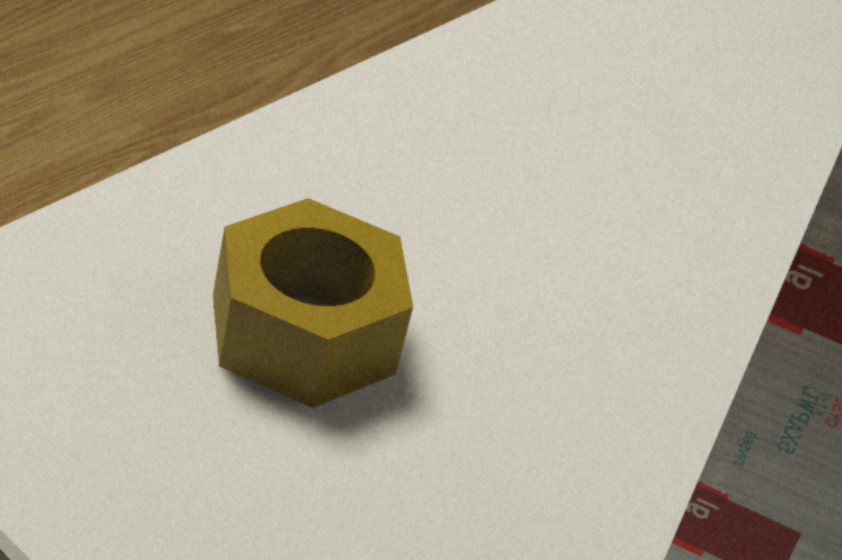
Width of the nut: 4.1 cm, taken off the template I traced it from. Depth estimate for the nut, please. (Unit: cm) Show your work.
Actual size ≈ 4.1 cm (from the question)
Edges: (216, 278), (406, 328)
Apparent size = √((406 - 216)² + (328 - 278)²) = 196 px
Focal length ≈ 2100 px
Depth = focal length × actual size / apparent size = 2100 × 4.1 / 196 = 43.9 cm
